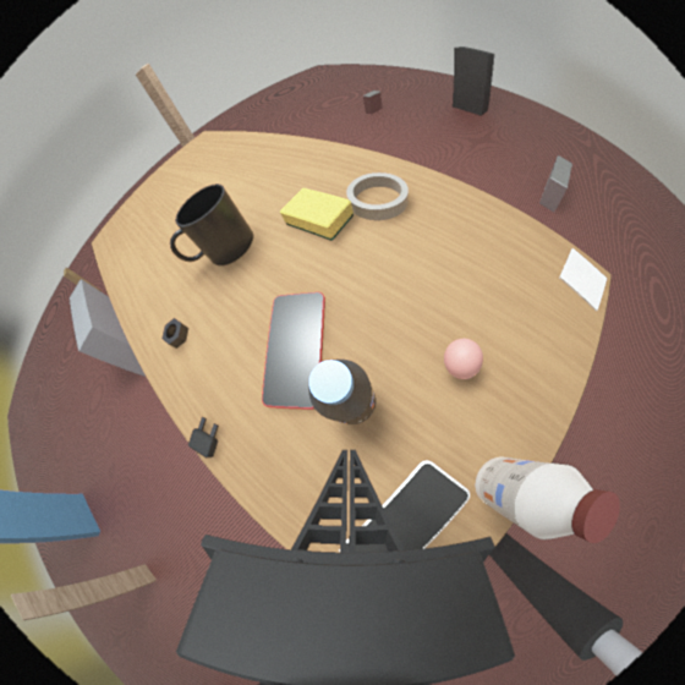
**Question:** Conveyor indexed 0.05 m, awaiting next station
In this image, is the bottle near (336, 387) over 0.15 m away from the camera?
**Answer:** Yes.

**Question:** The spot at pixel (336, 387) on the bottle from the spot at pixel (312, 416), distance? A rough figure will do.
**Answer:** 0.13 m.

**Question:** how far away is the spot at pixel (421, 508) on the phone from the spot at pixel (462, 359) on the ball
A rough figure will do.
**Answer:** 0.16 m.

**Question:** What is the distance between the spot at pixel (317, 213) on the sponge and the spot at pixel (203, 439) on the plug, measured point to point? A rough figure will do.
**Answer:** 0.34 m.

